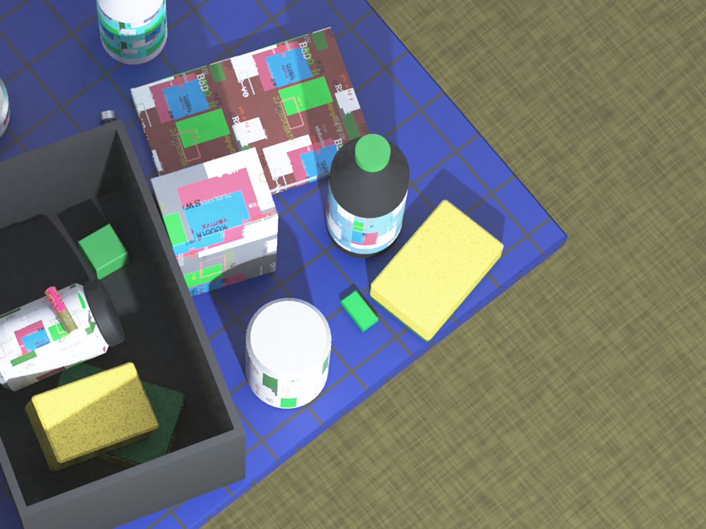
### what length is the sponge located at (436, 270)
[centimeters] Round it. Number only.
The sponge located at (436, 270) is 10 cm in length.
10

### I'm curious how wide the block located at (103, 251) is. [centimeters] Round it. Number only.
3

